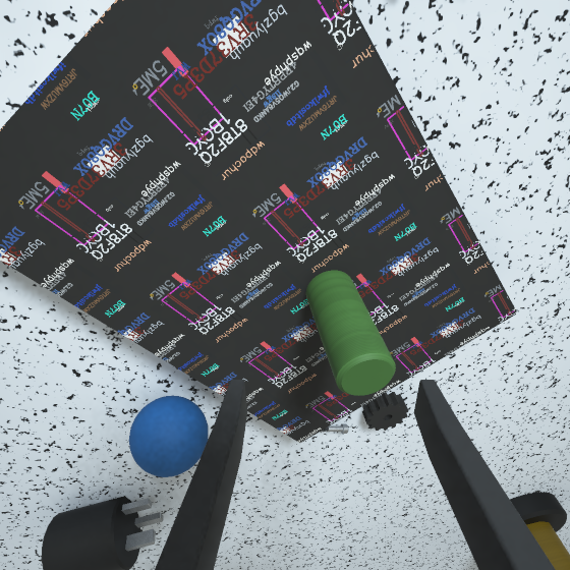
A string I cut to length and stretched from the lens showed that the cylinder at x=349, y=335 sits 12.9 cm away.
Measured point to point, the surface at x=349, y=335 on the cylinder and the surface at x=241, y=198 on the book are 5.6 cm apart.
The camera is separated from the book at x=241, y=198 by 13.5 cm.
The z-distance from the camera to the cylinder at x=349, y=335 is 12.9 cm.
